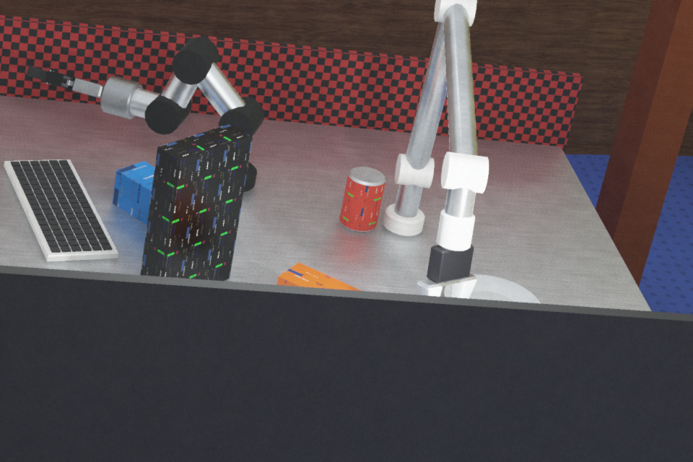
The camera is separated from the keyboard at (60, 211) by 3.21 metres.
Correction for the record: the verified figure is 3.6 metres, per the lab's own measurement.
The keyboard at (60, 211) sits 3.6 metres from the camera.
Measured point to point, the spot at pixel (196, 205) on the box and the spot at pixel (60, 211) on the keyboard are 0.41 metres apart.
